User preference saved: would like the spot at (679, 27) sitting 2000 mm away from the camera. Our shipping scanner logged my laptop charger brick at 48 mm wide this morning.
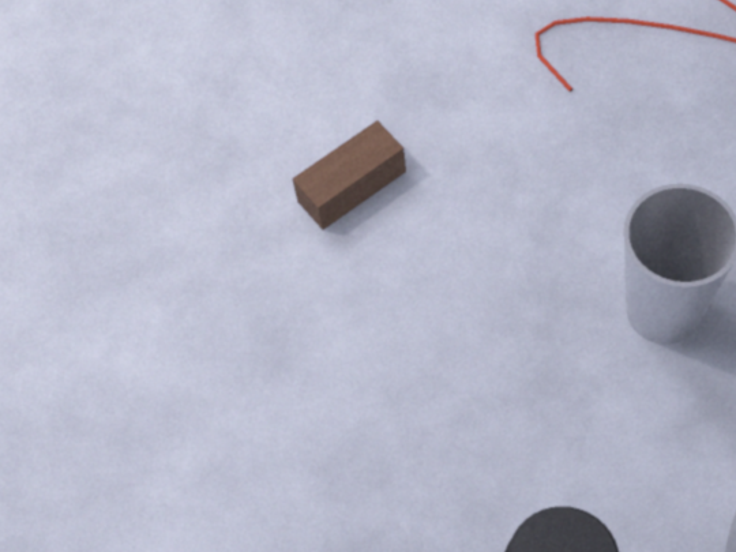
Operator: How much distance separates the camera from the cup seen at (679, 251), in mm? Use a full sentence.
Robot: Along the camera's viewing axis, the cup seen at (679, 251) is 906 mm out.
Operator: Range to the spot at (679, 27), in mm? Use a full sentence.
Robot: The scene depth at the spot at (679, 27) is 1023 mm.
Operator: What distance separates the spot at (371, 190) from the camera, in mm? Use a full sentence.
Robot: The camera sees the spot at (371, 190) at a depth of 976 mm.
